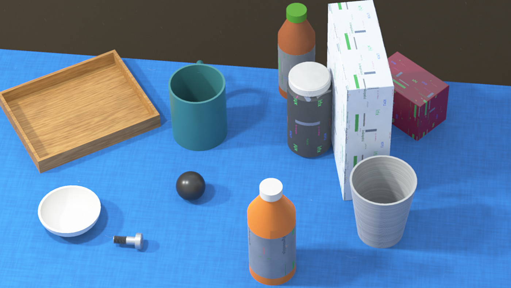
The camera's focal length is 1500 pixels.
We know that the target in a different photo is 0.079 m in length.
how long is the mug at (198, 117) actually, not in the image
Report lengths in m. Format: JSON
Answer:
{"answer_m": 0.13}
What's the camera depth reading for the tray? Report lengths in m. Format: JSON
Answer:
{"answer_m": 2.29}
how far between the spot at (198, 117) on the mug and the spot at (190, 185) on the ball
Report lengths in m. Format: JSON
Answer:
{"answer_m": 0.11}
